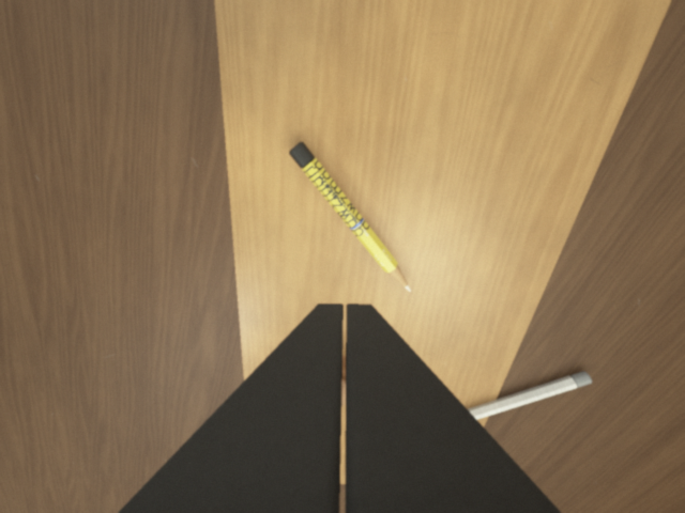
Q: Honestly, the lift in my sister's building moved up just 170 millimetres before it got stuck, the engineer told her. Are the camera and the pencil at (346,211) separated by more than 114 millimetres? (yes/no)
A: Yes.
